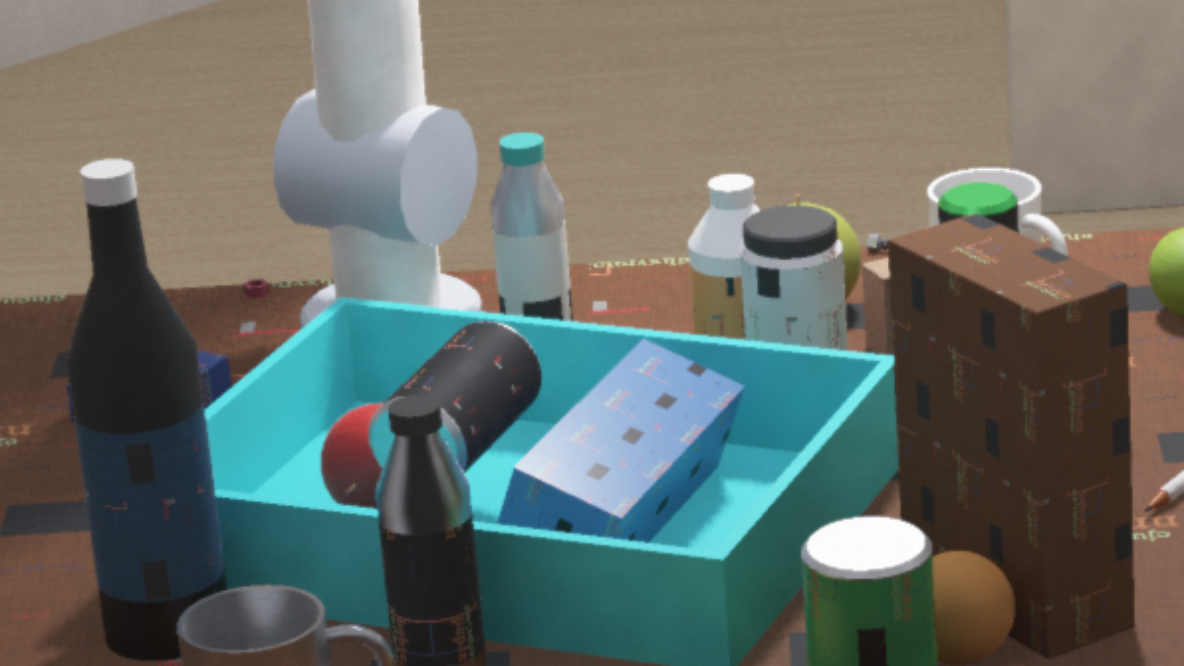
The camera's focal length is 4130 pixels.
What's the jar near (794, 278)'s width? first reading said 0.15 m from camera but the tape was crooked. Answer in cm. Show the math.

Depth ≈ 271.6 cm
Edges: (741, 281), (844, 276)
Apparent size = √((844 − 741)² + (281 − 276)²) = 103 px
Physical size = depth × apparent size / focal length = 271.6 × 103 / 4130 = 6.8 cm
